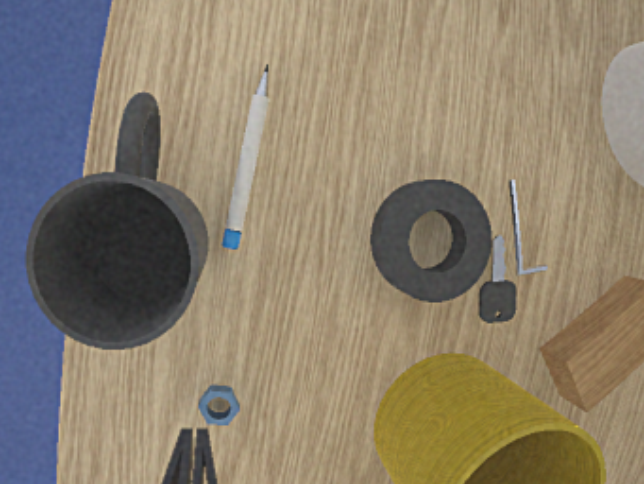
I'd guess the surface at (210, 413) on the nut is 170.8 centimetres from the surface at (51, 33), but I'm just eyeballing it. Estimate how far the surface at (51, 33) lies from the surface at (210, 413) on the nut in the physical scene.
Straight line: 92.9 centimetres.
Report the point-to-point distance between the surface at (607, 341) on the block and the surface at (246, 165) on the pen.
It comes to 22.6 centimetres.
